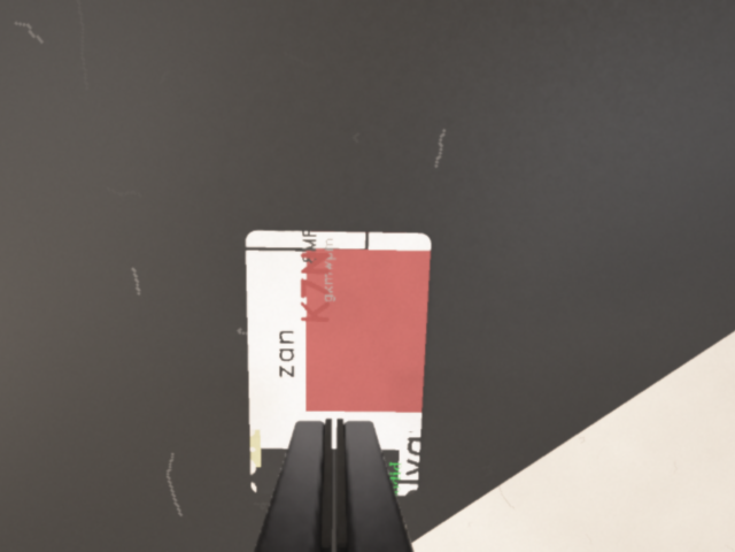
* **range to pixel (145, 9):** 142mm
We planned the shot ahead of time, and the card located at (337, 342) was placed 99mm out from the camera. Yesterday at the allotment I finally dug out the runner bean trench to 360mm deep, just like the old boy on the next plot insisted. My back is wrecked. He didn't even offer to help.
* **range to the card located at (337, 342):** 99mm
